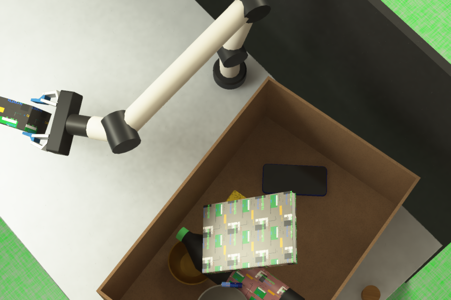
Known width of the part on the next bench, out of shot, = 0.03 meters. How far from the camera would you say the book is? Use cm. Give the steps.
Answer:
Real span: about 15.2 cm
Edge pixels: (245, 199), (253, 268)
Apparent span = sqrt((253 - 245)^2 + (268 - 199)^2) = 69 px
Focal length: about 820 px
Distance from the camera = focal length * real span / apparent span = 820 * 15.2 / 69 = 180.6 cm
